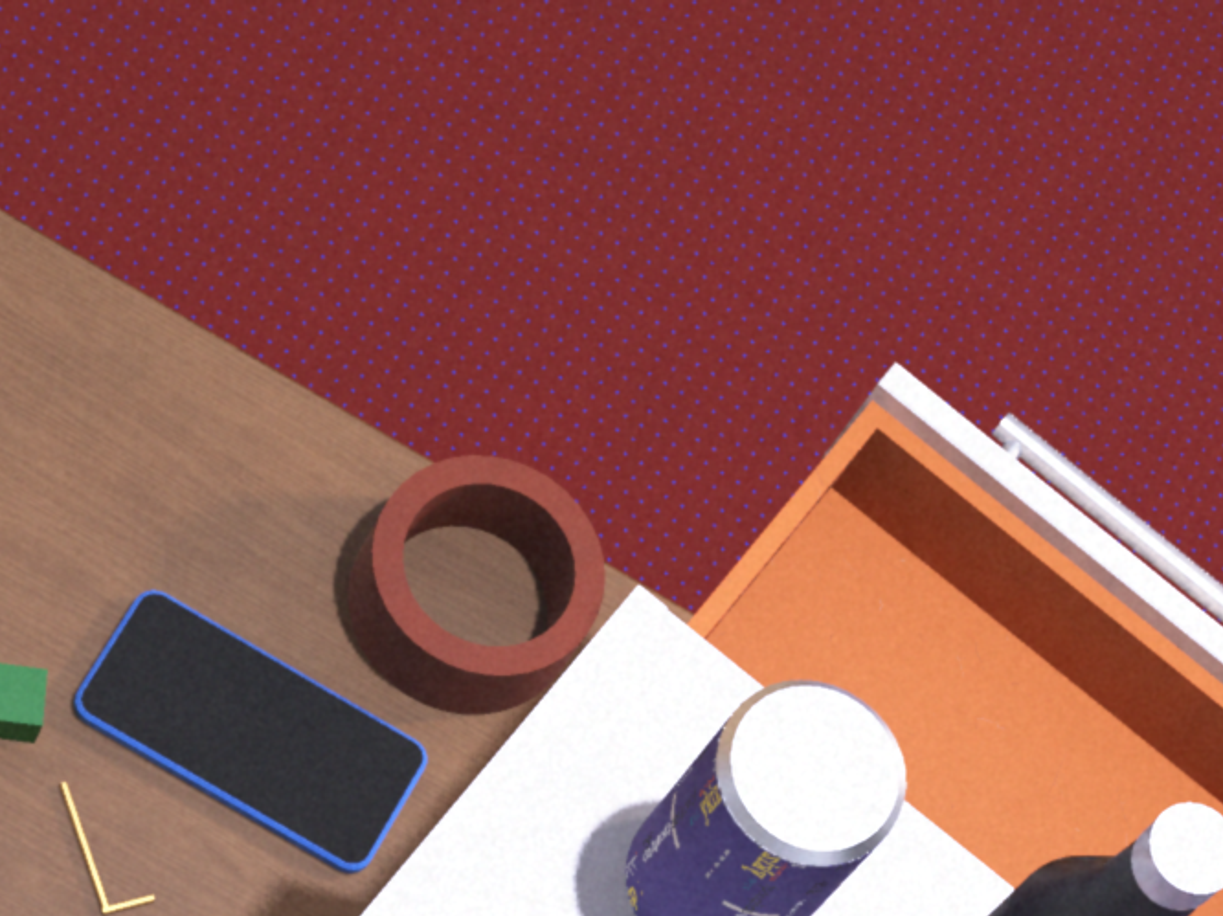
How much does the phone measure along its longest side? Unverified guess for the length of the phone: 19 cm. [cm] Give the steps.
Depth ≈ 206.7 cm
Edges: (105, 647), (396, 816)
Span in pixels = √((396 - 105)² + (816 - 647)²) = 337 px
Focal length ≈ 4850 px
True span = depth × span in pixels / focal length = 206.7 × 337 / 4850 = 14.4 cm
